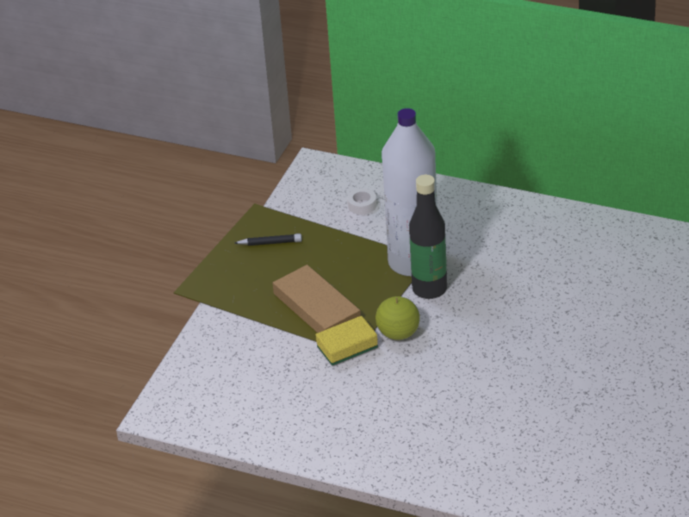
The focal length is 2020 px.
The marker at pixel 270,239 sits 3.53 meters from the camera.
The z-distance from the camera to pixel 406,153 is 3.3 meters.
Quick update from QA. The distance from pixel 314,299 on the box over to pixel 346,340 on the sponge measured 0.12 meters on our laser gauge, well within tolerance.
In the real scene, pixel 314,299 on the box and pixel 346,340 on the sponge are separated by 0.12 meters, point to point.
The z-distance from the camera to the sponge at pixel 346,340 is 3.27 meters.
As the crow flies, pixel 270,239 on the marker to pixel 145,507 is 0.69 meters.
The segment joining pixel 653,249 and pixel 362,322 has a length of 0.53 meters.
